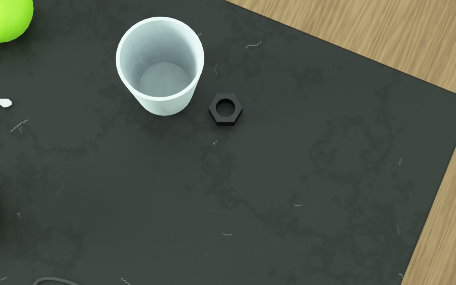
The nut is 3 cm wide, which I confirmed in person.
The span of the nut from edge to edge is 3 cm.
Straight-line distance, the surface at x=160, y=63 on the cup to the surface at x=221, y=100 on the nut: 7 cm.
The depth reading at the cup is 125 cm.
